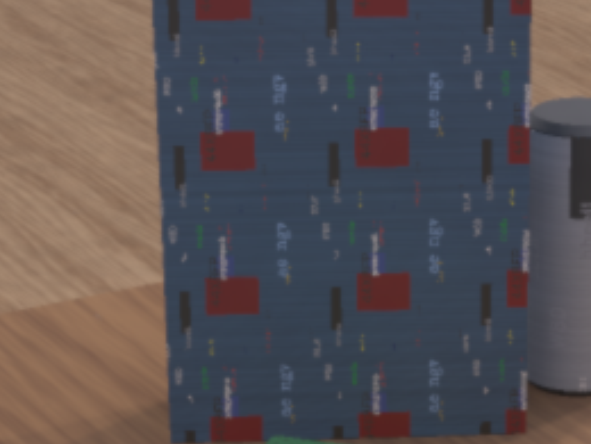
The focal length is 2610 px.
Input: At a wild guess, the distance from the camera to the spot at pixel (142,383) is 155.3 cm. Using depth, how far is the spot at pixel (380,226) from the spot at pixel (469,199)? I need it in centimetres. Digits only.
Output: 4.1
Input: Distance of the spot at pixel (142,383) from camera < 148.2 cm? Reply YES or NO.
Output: YES
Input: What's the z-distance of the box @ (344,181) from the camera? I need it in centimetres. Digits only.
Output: 114.5
